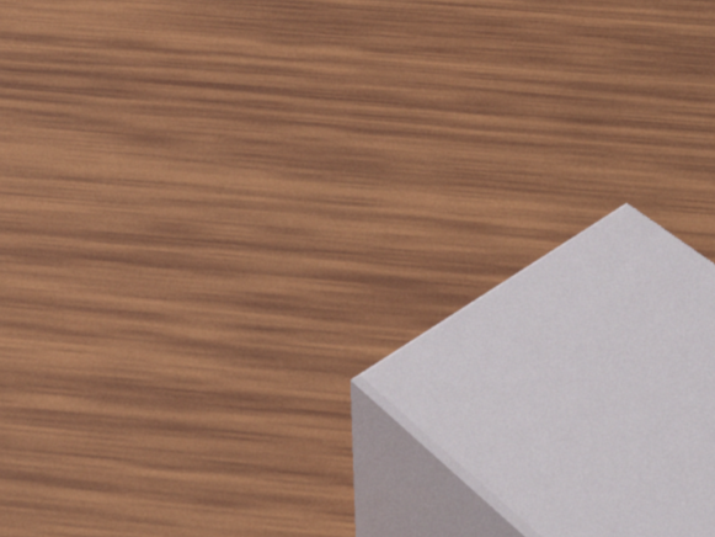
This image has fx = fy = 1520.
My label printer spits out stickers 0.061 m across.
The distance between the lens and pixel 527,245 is 0.287 m.
